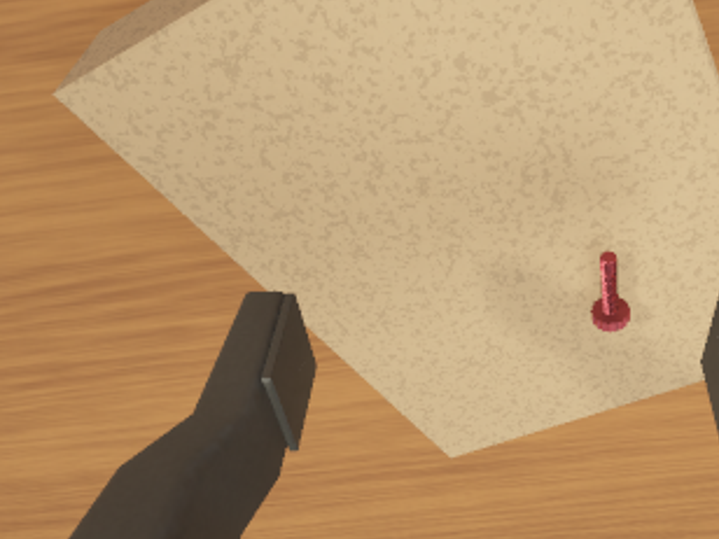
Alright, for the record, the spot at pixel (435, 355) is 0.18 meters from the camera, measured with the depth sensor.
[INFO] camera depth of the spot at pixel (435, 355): 0.18 meters
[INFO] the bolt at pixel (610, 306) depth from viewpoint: 0.15 meters
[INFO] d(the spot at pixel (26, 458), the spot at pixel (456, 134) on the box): 0.21 meters
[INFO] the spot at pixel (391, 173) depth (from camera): 0.14 meters
